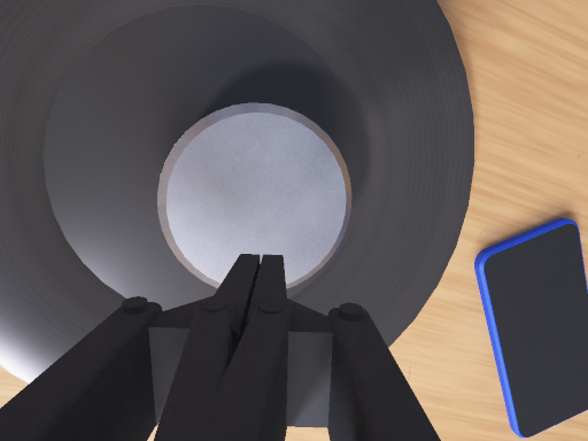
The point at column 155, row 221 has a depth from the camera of 7.9 inches.
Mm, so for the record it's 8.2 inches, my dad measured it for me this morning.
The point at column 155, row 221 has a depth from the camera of 8.2 inches.
